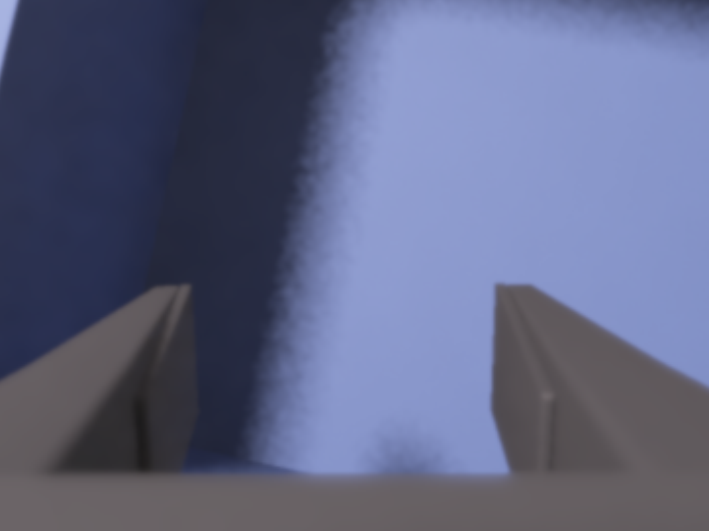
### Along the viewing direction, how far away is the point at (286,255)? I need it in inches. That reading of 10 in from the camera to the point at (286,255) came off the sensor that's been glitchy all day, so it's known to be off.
7.7 in.

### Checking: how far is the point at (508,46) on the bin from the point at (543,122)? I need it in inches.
0.7 in.

